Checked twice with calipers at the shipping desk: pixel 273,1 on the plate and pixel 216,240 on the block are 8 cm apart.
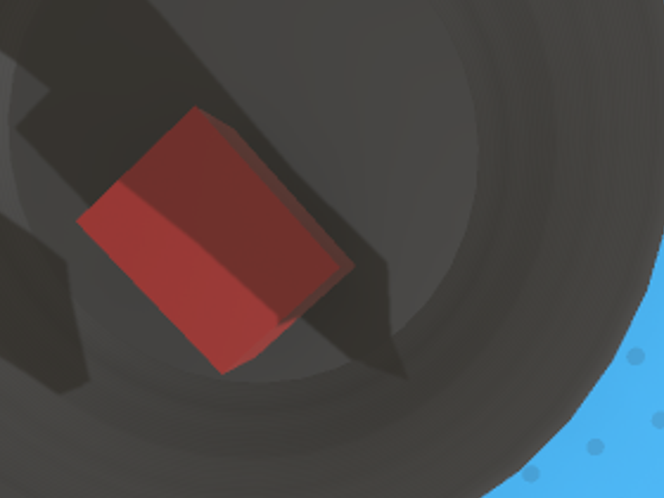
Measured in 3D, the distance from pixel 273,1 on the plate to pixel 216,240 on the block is 8 cm.
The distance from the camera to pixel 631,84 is 19 cm.
